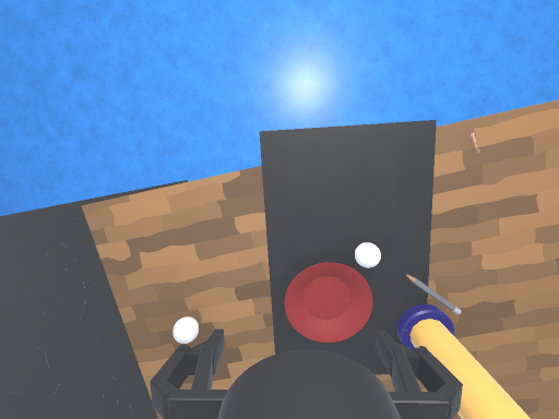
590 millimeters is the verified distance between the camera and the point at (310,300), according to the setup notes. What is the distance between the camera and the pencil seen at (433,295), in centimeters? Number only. 57.2
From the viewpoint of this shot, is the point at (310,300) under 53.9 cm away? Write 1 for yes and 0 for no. 0
